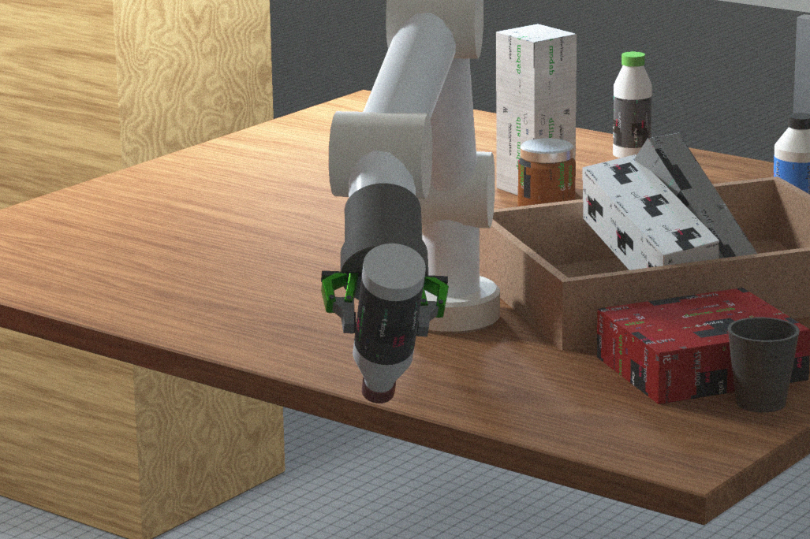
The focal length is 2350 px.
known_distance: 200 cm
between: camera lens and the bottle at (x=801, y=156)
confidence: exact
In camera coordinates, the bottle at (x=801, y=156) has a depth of 200 cm.
